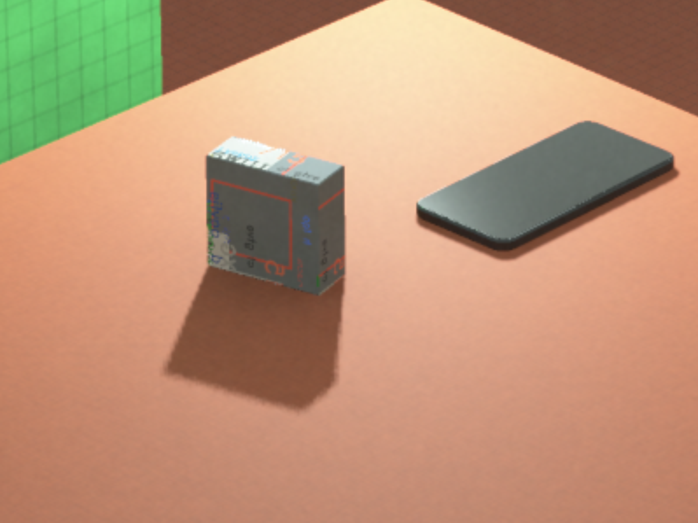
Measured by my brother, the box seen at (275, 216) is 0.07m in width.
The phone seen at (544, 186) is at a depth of 3.18m.
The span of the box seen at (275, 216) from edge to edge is 0.07m.
